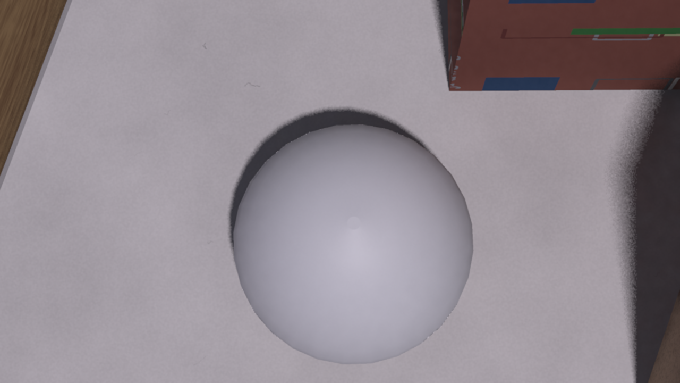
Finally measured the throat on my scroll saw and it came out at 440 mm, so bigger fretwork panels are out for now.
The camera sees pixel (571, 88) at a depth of 545 mm.
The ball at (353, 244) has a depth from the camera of 472 mm.
